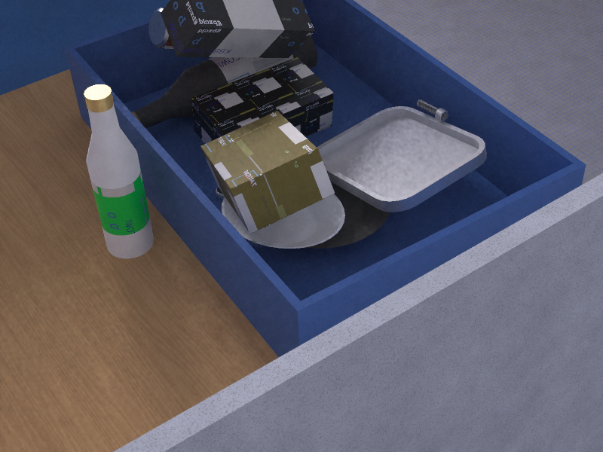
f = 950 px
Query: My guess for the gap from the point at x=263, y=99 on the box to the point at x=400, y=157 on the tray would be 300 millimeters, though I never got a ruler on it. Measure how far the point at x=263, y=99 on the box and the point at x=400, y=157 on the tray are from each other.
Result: 219 millimeters
